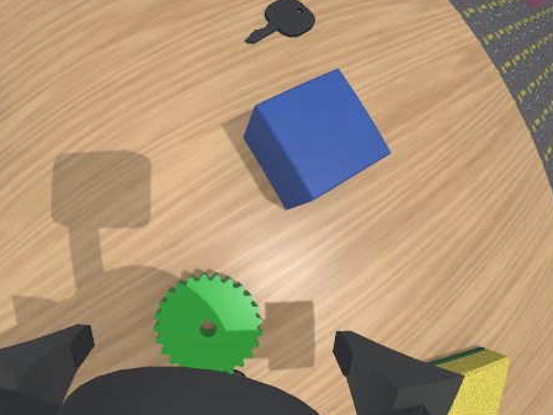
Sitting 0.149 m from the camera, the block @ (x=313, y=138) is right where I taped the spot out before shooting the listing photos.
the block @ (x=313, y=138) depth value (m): 0.149
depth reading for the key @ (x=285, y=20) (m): 0.206
